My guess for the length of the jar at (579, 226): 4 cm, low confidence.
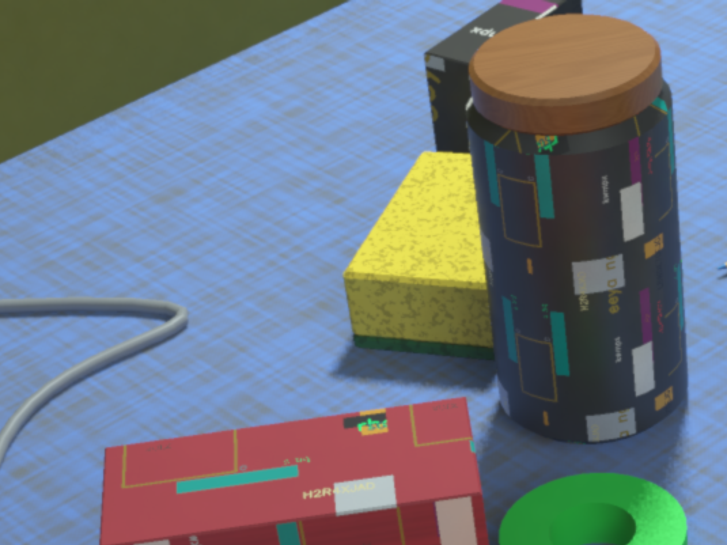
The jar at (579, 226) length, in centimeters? ~16 cm
